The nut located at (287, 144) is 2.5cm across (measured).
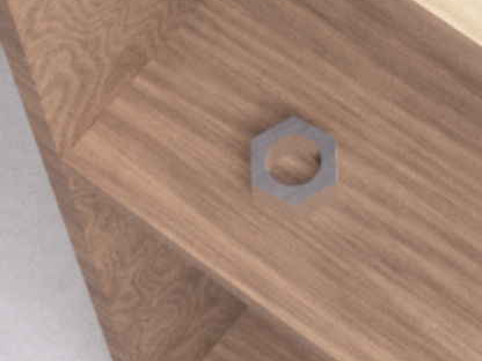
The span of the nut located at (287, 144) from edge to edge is 2.5cm.
